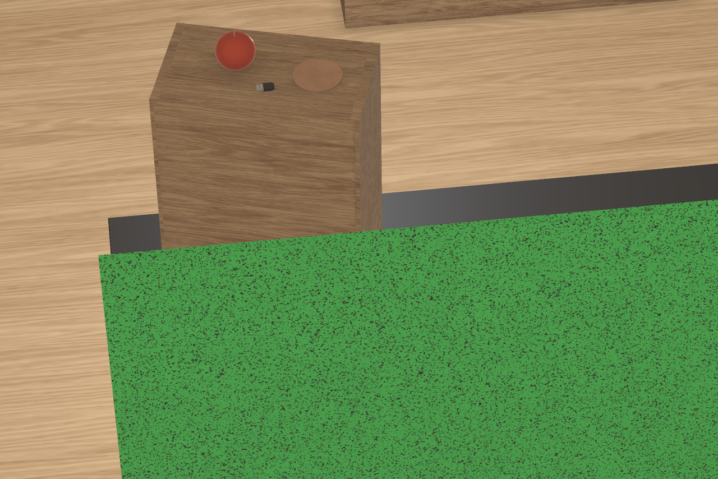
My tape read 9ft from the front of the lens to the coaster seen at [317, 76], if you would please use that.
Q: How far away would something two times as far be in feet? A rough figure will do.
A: 18
